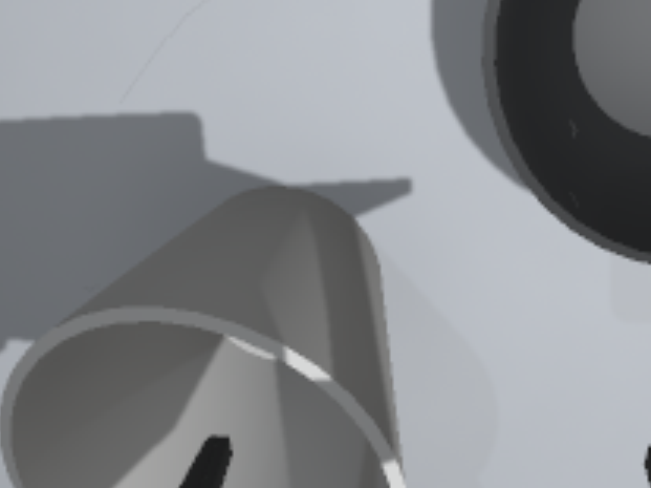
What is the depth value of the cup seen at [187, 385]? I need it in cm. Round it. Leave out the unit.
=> 23
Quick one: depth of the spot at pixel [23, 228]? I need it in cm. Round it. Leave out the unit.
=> 25
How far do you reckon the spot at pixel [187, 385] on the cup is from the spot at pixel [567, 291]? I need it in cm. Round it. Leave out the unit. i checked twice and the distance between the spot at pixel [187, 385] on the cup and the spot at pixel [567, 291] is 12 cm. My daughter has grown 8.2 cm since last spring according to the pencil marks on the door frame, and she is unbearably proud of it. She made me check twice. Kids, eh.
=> 12
